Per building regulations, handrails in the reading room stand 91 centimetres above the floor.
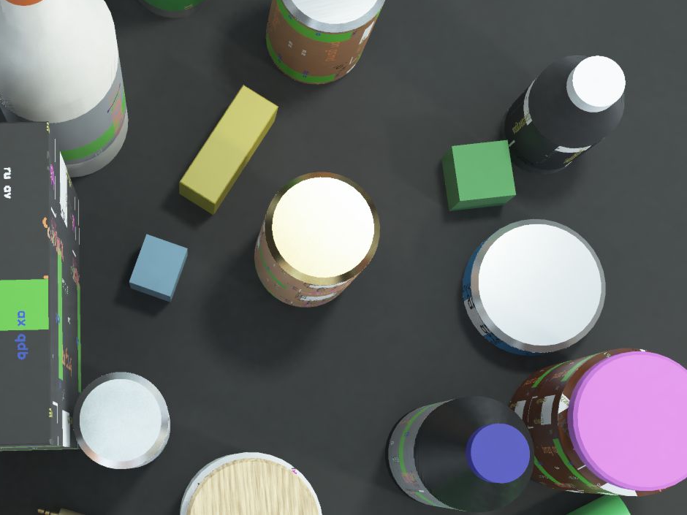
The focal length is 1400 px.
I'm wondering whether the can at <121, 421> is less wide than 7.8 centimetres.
Yes
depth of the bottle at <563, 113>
82.2 centimetres
